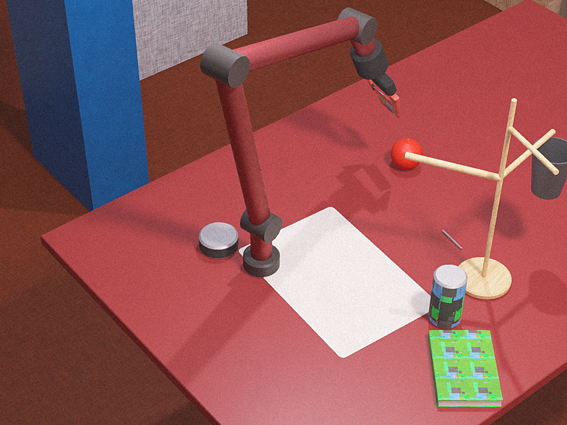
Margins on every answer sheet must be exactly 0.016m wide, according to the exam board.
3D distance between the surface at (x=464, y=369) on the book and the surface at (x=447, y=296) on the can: 0.14m
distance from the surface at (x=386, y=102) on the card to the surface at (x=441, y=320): 0.55m
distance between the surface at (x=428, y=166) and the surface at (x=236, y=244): 0.53m
